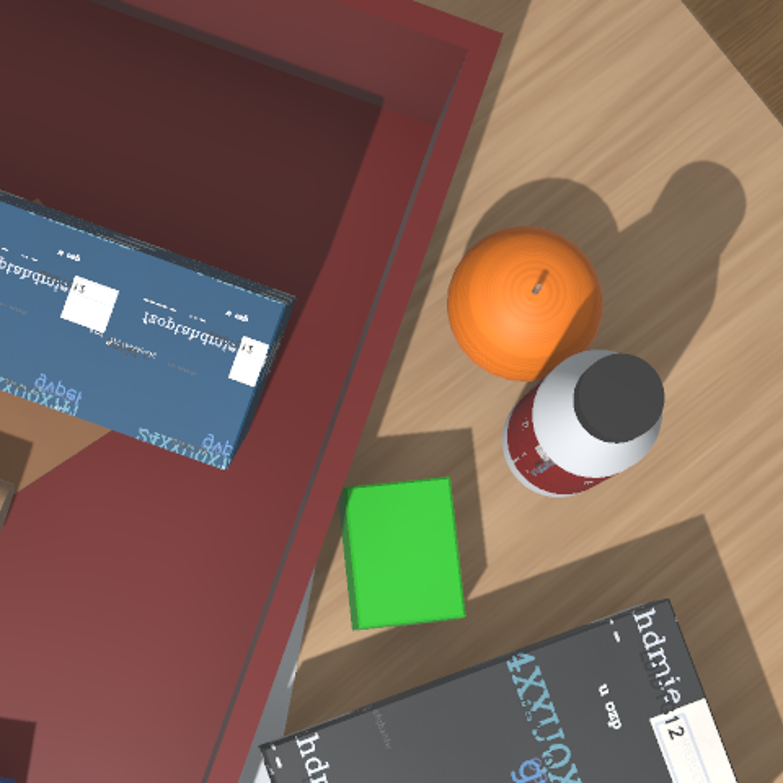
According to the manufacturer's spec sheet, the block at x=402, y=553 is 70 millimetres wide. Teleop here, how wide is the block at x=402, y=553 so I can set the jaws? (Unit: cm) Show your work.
Actual size = 7.0 cm, as given
No estimate is needed, so the answer is 7.0 cm.
